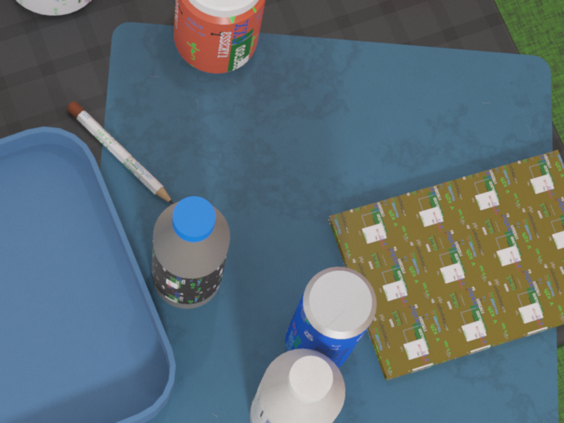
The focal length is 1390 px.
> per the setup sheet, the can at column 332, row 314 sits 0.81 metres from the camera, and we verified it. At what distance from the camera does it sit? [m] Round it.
0.81 metres.
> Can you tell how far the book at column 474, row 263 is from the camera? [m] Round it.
0.94 metres.
